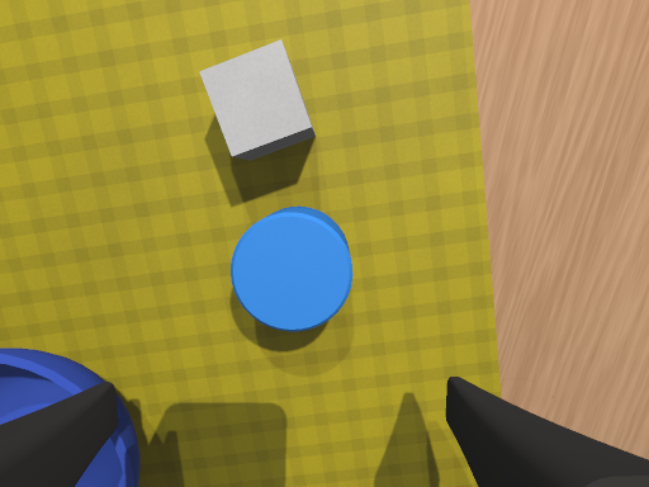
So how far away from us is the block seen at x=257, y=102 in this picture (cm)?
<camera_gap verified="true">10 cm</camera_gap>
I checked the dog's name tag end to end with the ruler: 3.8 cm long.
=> 10cm.
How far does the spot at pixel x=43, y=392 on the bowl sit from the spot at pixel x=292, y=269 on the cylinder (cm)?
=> 10.7cm.
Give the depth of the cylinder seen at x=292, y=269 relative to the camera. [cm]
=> 10.6cm.
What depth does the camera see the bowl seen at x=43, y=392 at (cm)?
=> 13.7cm.
